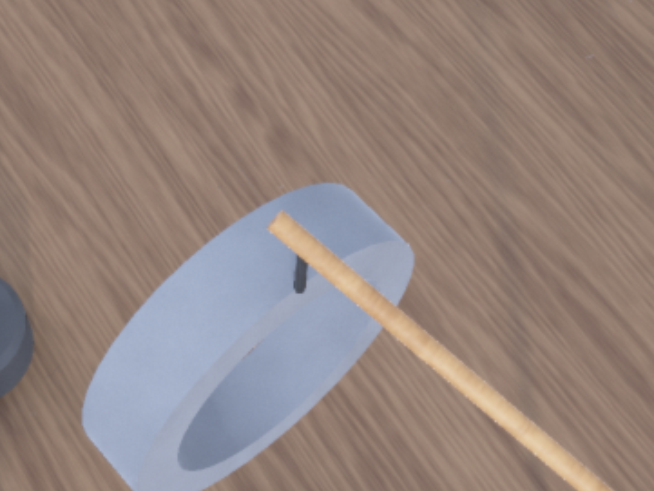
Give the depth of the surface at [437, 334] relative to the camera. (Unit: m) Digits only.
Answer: 0.618
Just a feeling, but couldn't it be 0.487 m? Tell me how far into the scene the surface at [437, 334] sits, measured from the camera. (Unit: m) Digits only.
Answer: 0.618
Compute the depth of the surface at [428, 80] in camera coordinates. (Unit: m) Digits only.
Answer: 0.705
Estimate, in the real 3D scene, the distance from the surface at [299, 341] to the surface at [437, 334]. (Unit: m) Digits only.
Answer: 0.273
